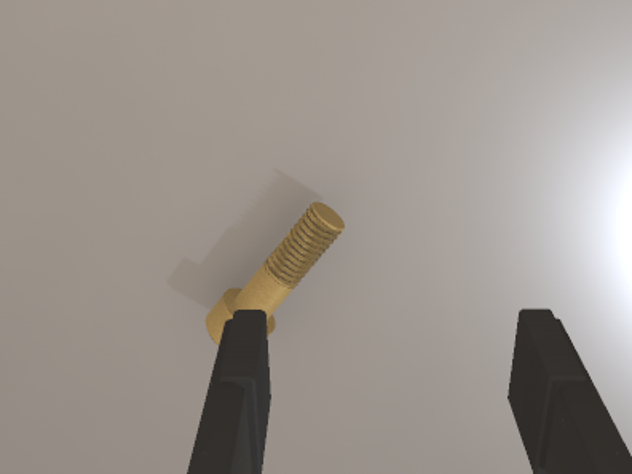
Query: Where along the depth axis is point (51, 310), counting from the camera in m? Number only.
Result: 0.297
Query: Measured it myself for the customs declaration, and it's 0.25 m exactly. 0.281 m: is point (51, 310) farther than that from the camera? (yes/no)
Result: No.
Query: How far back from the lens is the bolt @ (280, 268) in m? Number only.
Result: 0.223
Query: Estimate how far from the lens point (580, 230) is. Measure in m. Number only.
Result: 0.234
